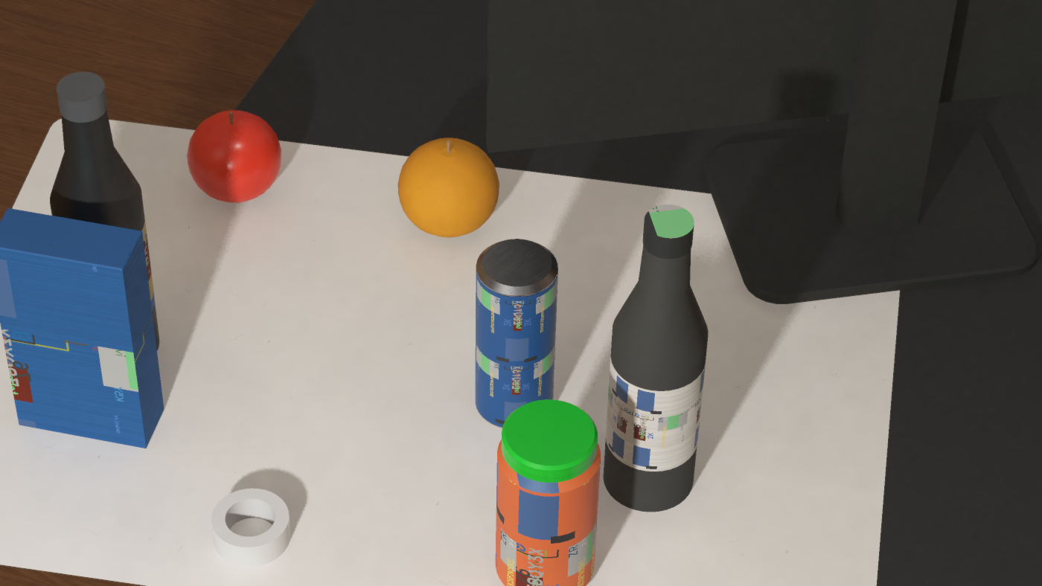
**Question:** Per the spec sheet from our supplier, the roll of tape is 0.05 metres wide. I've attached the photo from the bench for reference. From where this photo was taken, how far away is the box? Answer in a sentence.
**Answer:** It's 1.58 metres away.

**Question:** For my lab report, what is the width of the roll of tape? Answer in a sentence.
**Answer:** The answer is 0.05 metres.

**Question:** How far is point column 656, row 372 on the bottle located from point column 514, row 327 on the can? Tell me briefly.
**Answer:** 0.12 metres

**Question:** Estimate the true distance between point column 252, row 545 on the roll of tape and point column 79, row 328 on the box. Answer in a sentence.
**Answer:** I get 0.18 metres.

